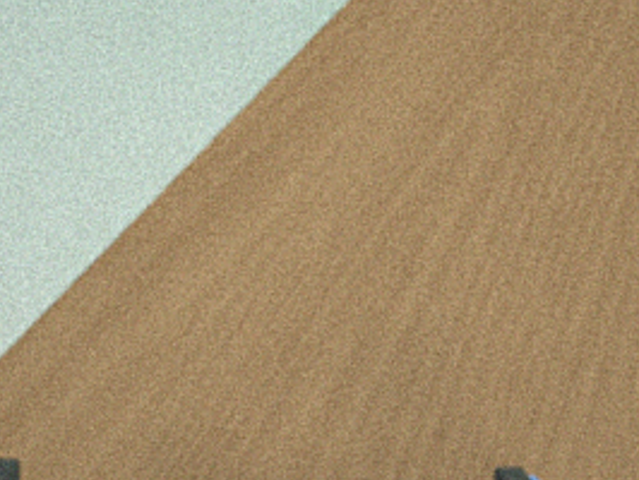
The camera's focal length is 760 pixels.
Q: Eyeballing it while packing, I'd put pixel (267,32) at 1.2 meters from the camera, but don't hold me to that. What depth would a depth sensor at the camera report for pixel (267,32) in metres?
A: about 1.57 meters
